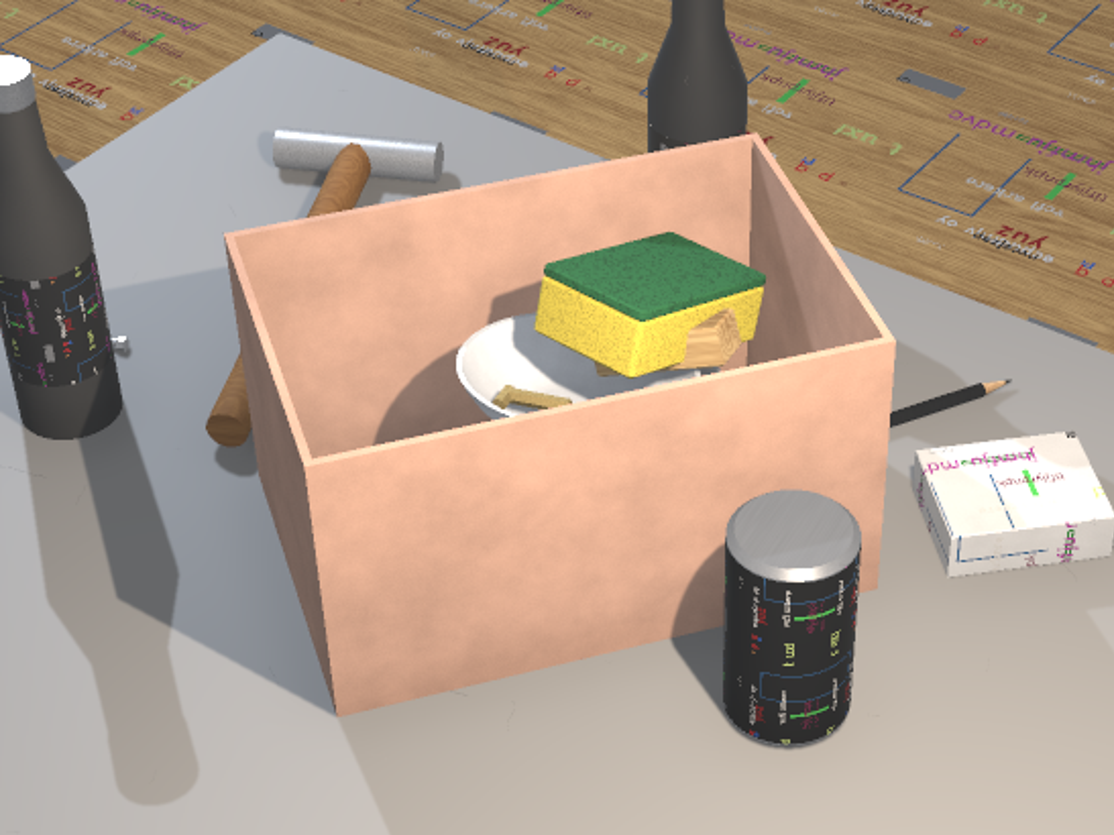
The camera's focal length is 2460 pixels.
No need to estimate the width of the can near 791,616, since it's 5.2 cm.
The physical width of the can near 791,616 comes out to 5.2 cm.
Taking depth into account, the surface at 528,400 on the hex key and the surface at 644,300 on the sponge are 7 cm apart.
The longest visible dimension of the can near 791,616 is 10.8 cm.
